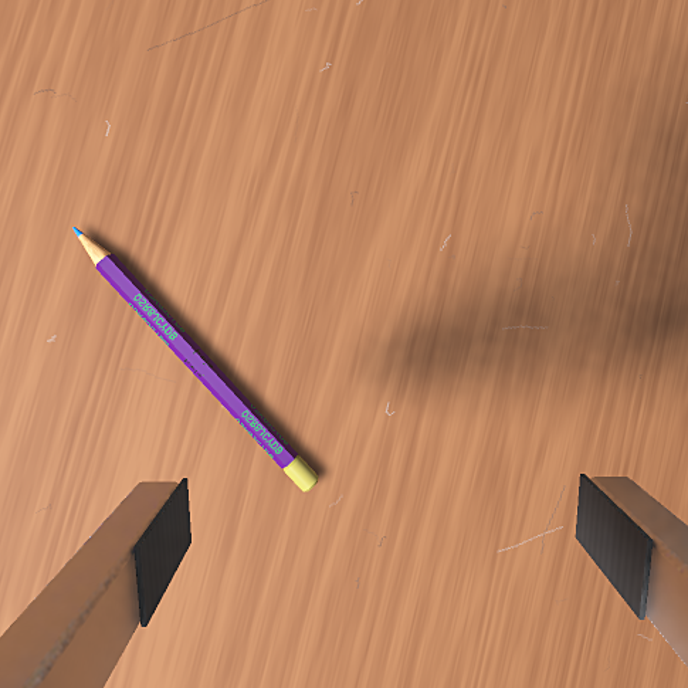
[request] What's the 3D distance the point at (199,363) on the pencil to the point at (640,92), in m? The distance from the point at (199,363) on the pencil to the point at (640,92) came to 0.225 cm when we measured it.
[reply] It looks closer to 0.225 metres, so I'd double-check that 0.225 cm.
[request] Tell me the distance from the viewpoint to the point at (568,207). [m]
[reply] The depth is 0.236 metres.
